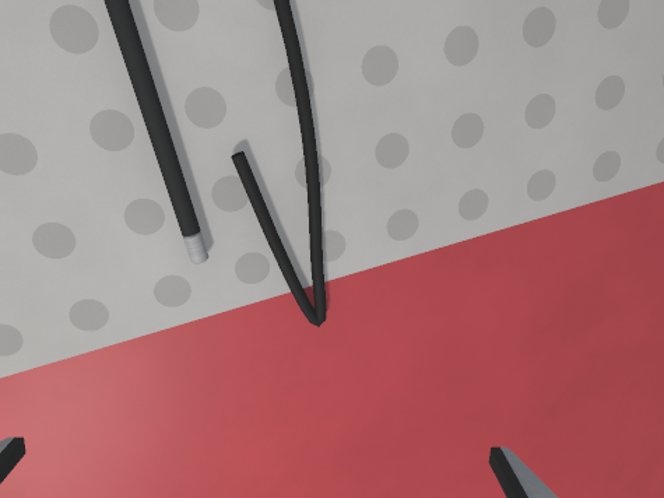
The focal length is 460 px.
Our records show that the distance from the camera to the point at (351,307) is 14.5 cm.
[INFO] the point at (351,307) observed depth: 14.5 cm
